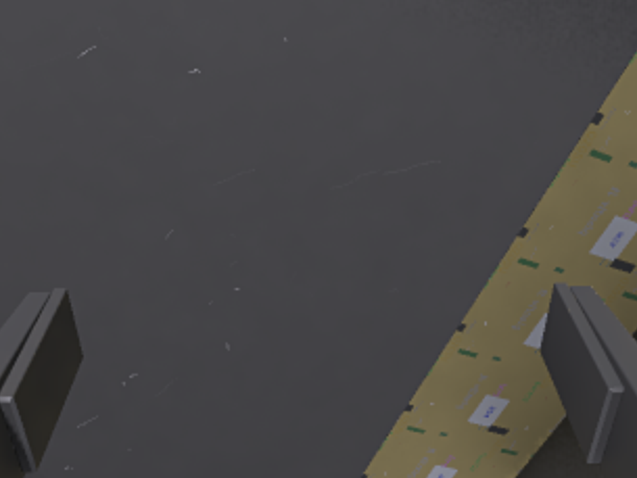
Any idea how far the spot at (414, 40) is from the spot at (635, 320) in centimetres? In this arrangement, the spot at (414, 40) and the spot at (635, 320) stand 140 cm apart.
140

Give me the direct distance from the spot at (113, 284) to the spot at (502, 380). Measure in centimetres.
136.3

